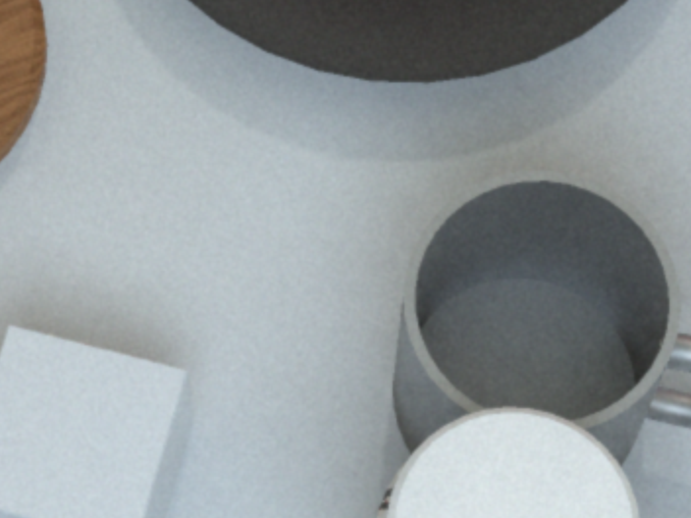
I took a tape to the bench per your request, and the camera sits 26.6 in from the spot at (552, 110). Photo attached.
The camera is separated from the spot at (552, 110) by 26.6 in.
